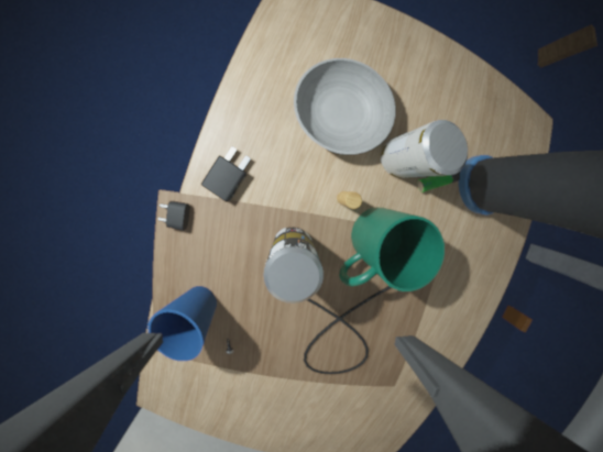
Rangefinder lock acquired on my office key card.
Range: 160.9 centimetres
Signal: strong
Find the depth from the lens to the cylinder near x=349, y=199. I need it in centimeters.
30.6 centimetres
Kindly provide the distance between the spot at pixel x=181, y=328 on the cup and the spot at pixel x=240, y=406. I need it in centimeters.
20.4 centimetres
